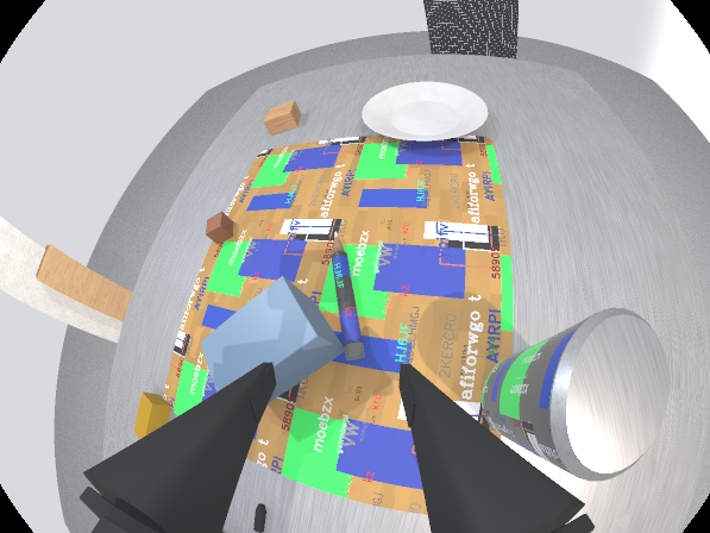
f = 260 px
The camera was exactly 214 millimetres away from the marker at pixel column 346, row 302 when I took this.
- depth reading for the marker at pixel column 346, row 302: 214 millimetres
